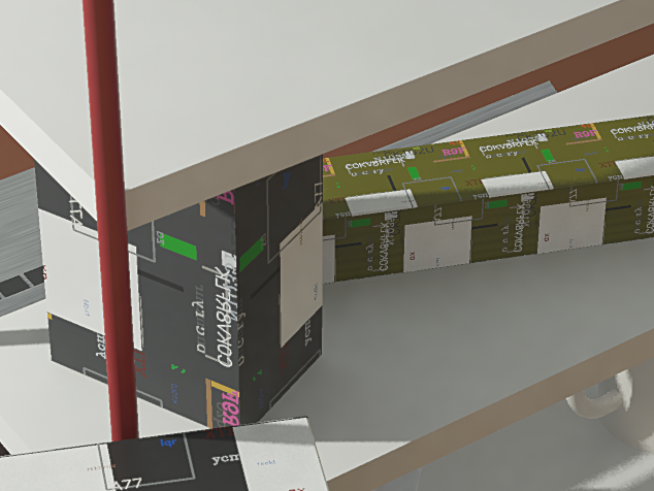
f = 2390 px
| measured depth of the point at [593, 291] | 1.08 m |
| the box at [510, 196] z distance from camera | 1.07 m |
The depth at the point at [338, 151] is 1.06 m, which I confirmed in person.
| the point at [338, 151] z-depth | 1.06 m |
